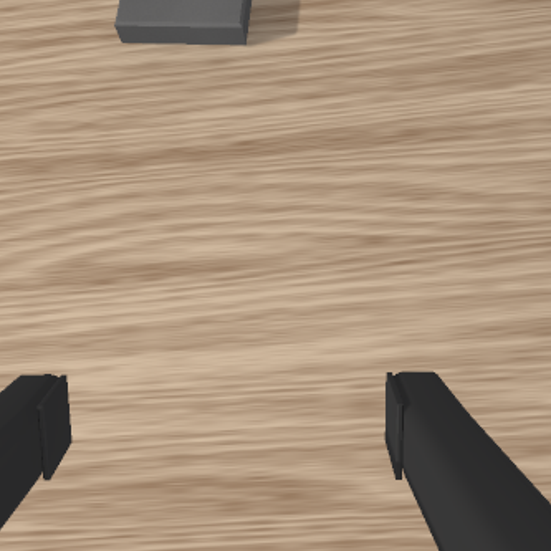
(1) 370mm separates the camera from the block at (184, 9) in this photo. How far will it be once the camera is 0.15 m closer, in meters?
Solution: 0.22
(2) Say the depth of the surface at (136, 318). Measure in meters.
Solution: 0.336
